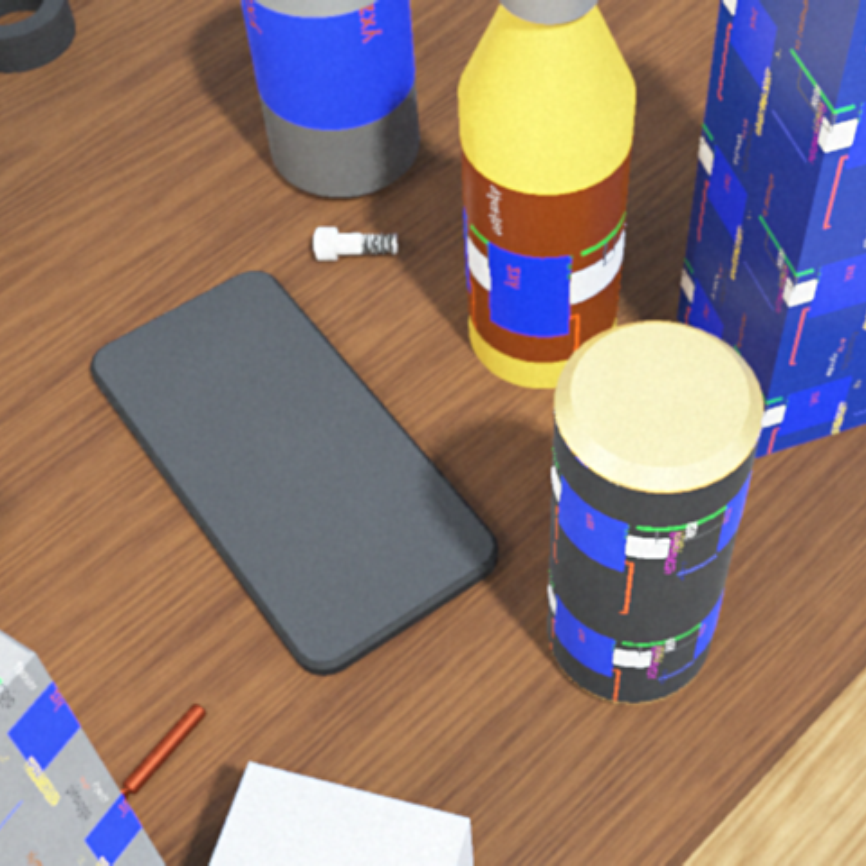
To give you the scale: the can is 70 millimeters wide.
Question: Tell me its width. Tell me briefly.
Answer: 70 millimeters

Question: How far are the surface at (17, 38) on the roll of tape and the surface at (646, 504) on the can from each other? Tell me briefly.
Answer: 556 millimeters

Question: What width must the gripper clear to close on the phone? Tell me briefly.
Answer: 109 millimeters

